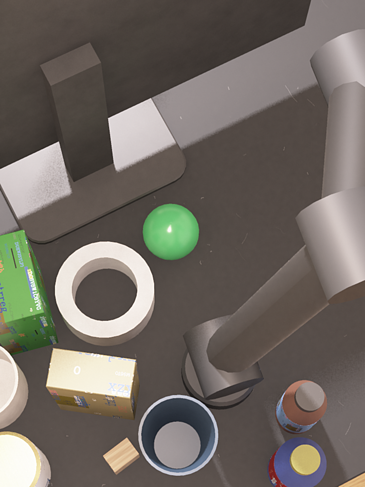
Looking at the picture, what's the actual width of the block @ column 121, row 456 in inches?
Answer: 1.3 inches
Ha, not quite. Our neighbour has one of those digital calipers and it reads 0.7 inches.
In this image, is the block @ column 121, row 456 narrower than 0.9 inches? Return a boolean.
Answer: true
